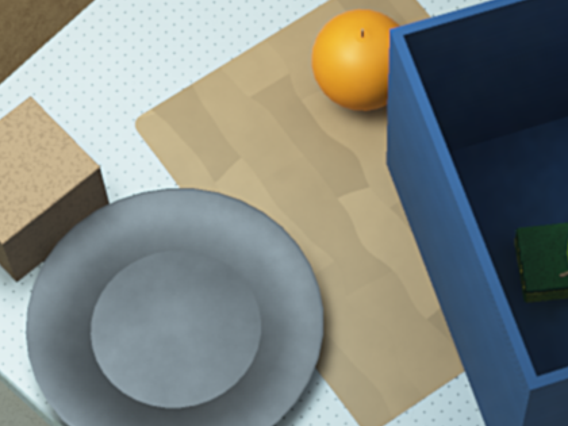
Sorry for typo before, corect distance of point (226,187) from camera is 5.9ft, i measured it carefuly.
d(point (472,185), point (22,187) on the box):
1.2ft
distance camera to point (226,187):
5.9ft
